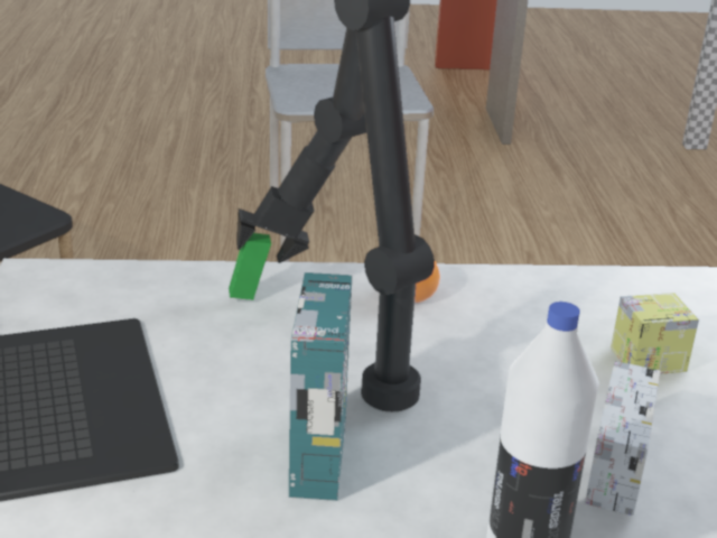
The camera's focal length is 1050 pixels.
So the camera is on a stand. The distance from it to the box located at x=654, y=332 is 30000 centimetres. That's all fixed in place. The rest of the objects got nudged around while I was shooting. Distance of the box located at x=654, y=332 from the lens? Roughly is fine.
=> It looks closer to 143 centimetres, so I'd double-check that 30000 centimetres.
